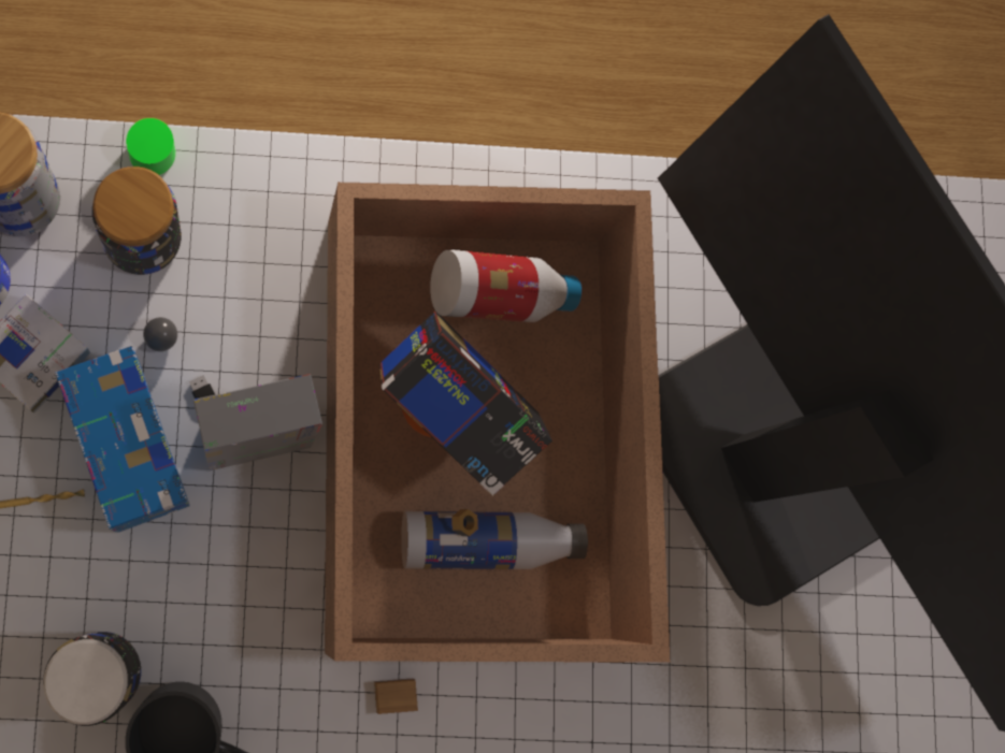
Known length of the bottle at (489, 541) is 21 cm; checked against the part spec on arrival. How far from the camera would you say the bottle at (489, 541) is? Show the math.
Real size ≈ 21.0 cm (as stated)
Endpoints: (401, 540), (587, 540)
Apparent size = 587 - 401 = 186 px
Focal length ≈ 1330 px
Distance = focal length × real size / apparent size = 1330 × 21.0 / 186 = 150.2 cm
